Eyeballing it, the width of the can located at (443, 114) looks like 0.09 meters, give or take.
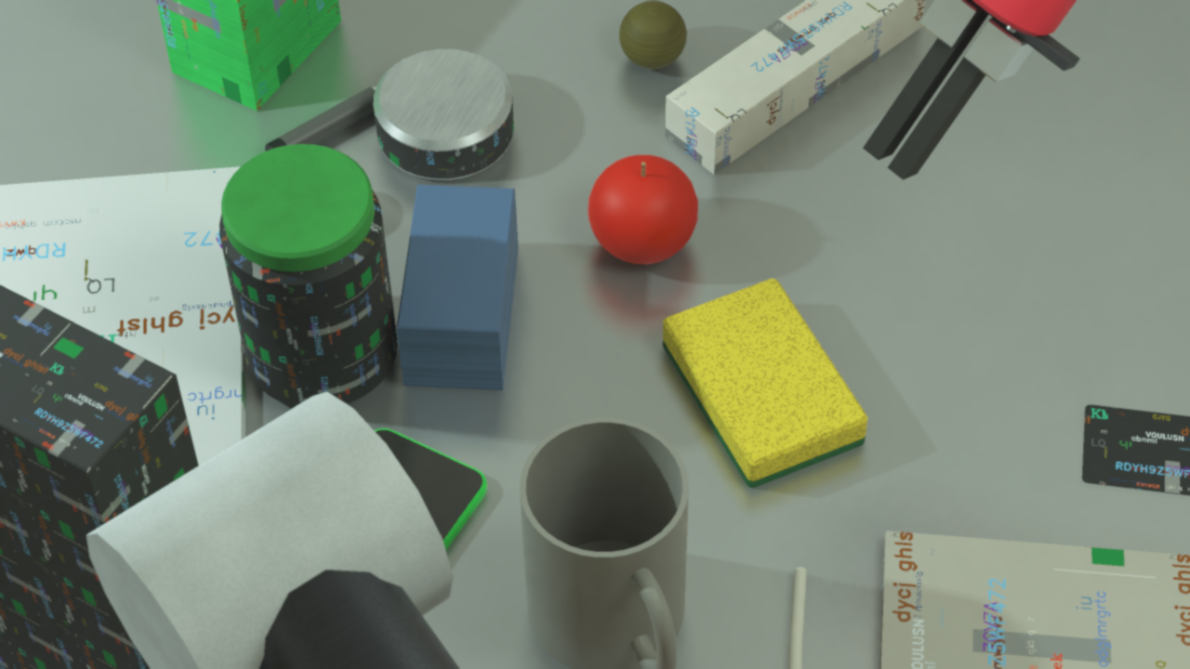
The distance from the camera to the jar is 1.27 meters.
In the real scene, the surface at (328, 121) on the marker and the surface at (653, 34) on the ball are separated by 0.21 meters, point to point.
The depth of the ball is 1.49 meters.
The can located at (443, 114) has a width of 0.08 meters.
